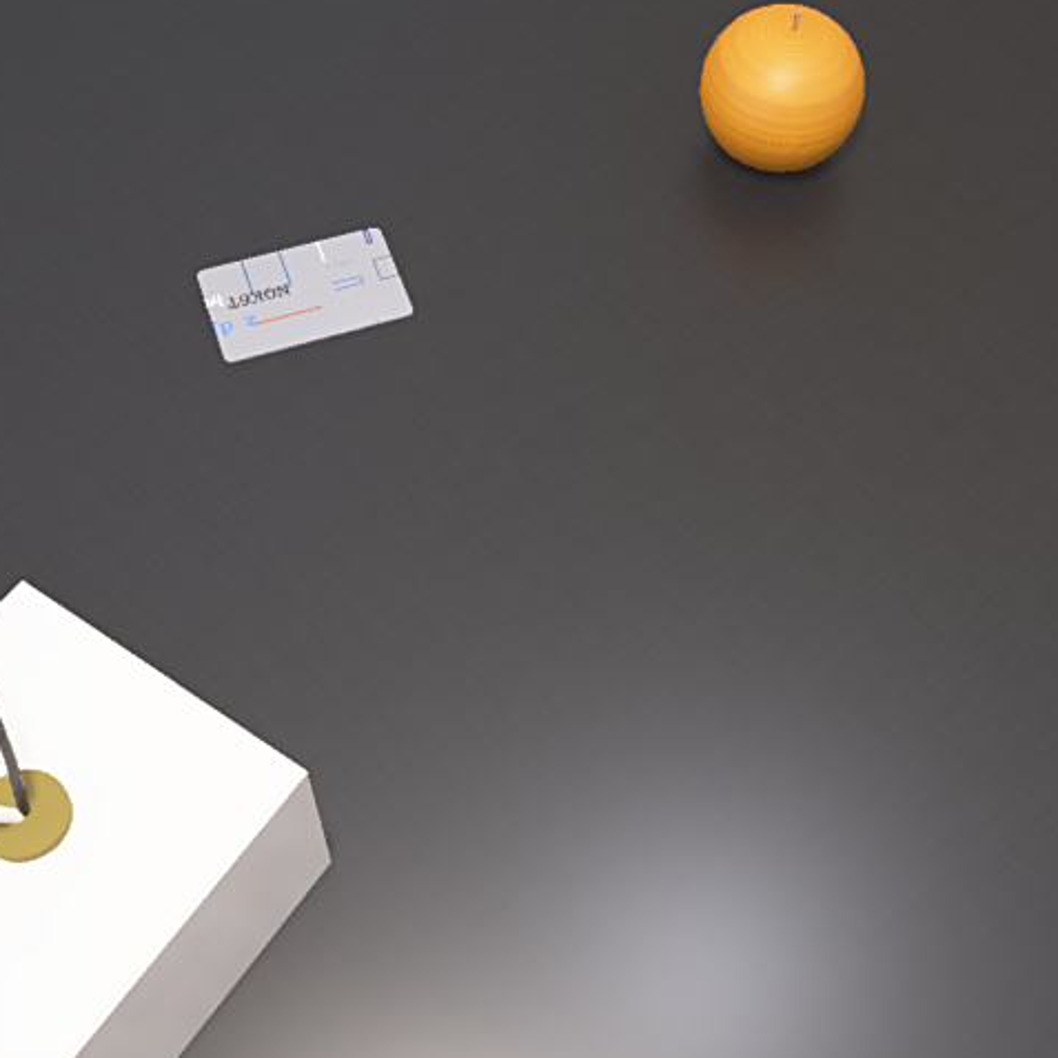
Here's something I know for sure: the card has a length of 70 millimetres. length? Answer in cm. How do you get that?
Real span: about 7.0 cm (your figure)
Answer: 7.0 cm
